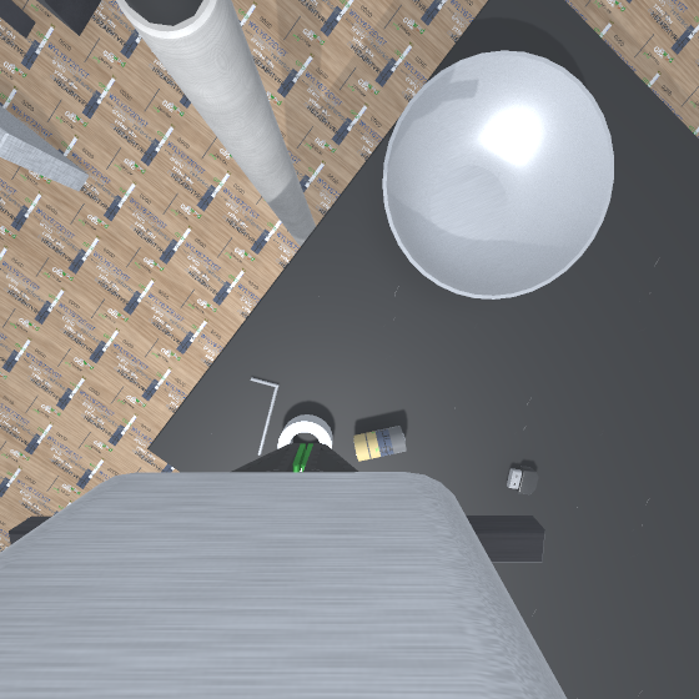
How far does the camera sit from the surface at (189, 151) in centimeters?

107 centimeters.

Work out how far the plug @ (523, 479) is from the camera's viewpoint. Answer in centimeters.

31.6 centimeters.

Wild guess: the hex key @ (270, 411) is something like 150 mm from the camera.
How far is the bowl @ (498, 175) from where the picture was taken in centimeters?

27.9 centimeters.

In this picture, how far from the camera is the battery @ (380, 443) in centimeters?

29.3 centimeters.

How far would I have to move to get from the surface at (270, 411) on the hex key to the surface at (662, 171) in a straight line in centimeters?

45.2 centimeters.

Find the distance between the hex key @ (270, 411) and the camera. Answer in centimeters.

31 centimeters.

